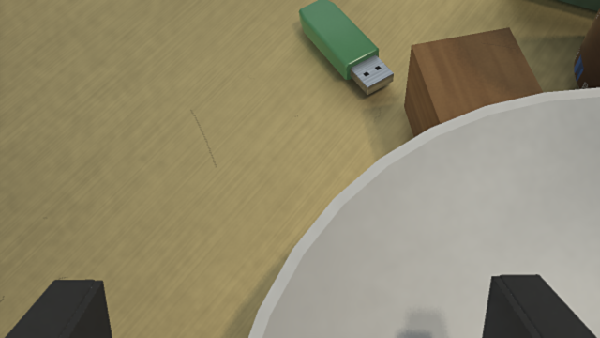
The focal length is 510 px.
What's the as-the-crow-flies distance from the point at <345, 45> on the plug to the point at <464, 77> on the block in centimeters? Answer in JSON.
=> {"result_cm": 5.7}
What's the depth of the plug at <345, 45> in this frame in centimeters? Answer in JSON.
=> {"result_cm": 19.8}
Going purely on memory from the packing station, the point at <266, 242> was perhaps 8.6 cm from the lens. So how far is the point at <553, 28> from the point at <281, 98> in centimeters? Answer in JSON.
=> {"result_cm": 11.2}
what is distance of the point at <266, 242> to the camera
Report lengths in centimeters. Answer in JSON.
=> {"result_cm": 16.8}
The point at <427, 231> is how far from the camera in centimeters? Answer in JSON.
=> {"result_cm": 14.2}
